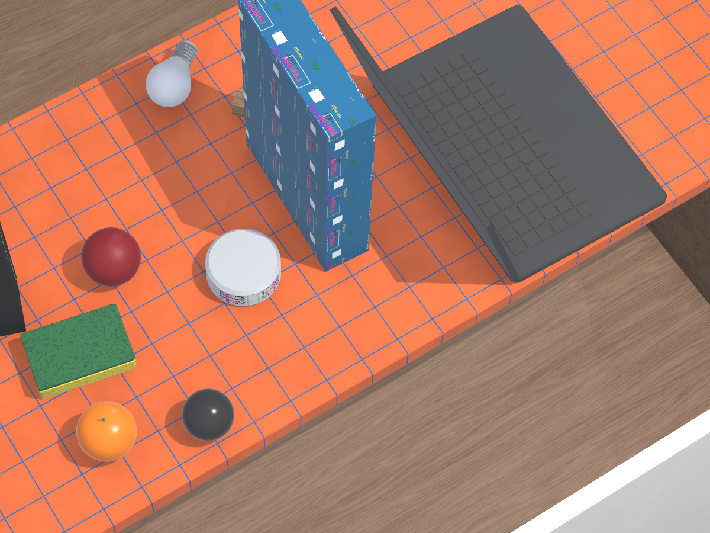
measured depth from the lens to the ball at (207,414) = 2.05 metres
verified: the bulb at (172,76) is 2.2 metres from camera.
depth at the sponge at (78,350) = 2.07 metres
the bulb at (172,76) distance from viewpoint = 2.2 metres
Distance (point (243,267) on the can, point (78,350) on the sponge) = 0.2 metres
